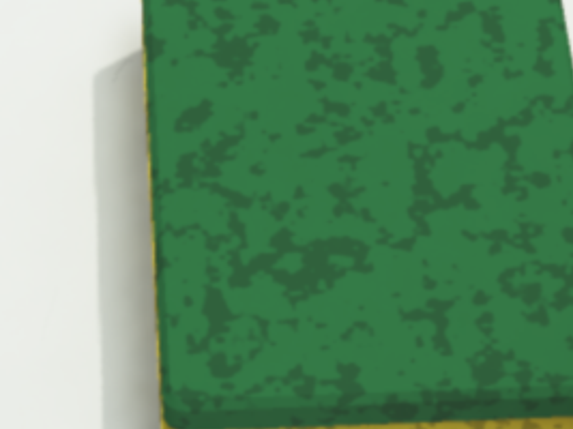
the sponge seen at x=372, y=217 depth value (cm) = 38.7
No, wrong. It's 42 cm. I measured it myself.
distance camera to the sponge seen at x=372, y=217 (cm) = 42
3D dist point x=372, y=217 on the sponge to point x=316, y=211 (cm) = 0.8
